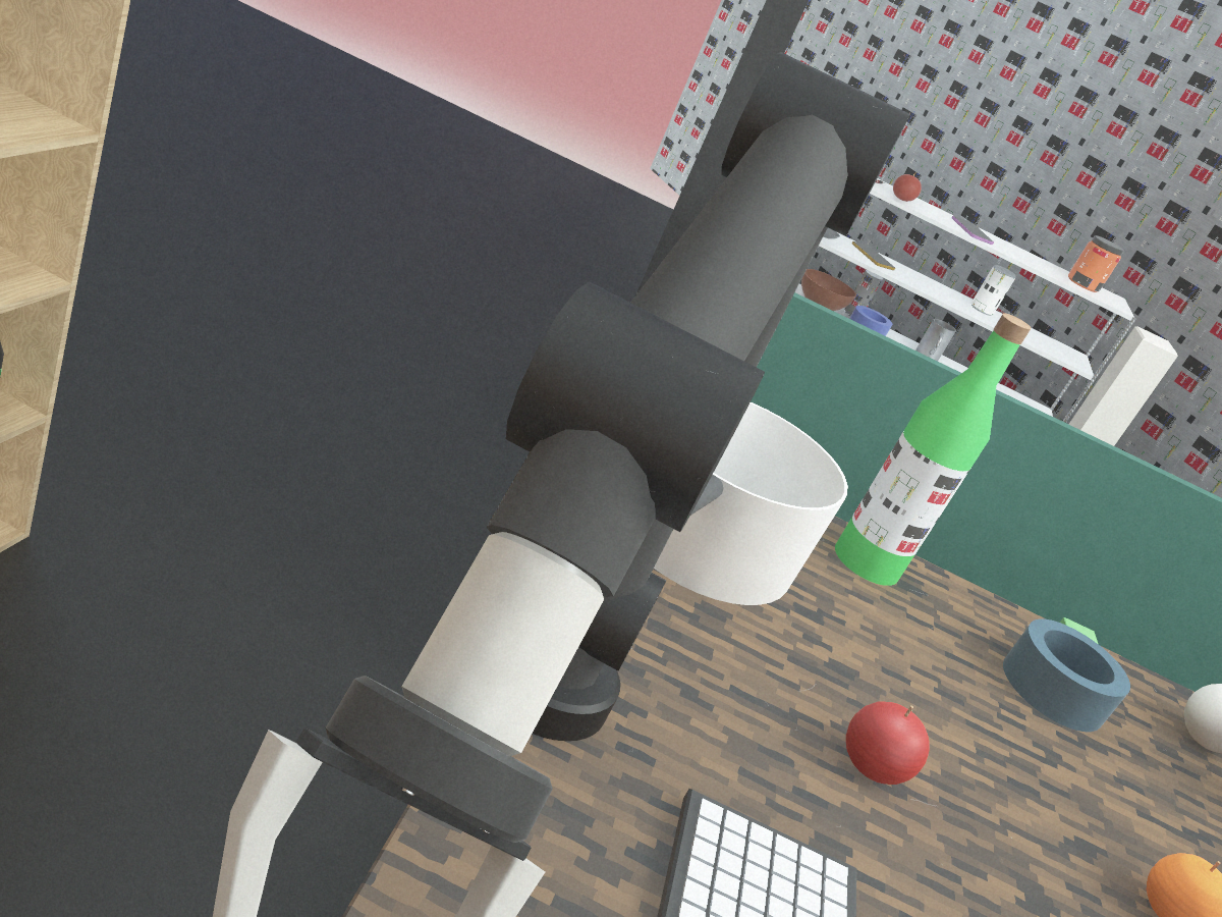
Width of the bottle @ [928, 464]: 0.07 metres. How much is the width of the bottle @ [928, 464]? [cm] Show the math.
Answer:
Real size: about 7.0 cm, as given
There's nothing to calculate: the width is 7.0 cm.
